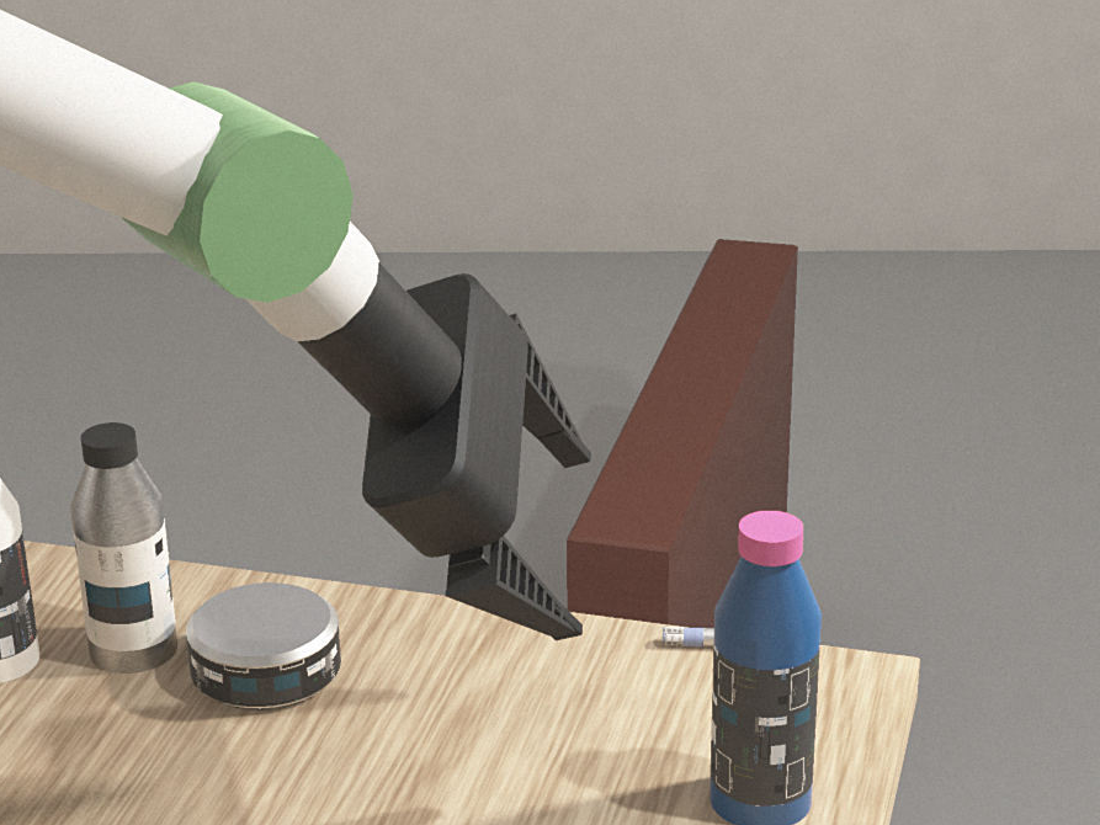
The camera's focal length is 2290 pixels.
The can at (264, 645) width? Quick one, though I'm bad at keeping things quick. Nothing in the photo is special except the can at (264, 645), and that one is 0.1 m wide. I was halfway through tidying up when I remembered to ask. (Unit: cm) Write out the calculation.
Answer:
True size = 10.0 cm (given)
So the width is 10.0 cm.
